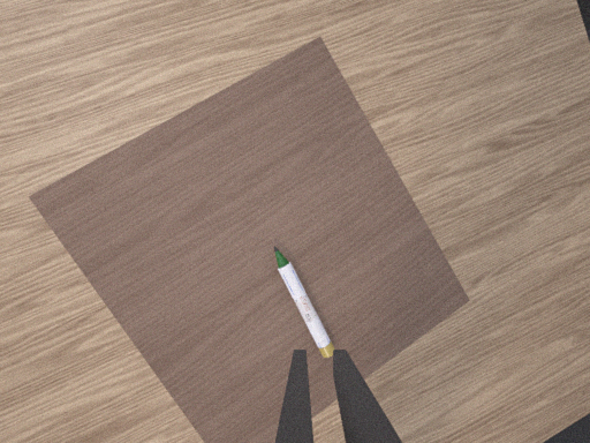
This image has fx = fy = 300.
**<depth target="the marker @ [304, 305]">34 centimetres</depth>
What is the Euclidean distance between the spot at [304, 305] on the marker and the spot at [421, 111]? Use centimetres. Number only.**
27.8

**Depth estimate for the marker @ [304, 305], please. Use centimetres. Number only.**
34

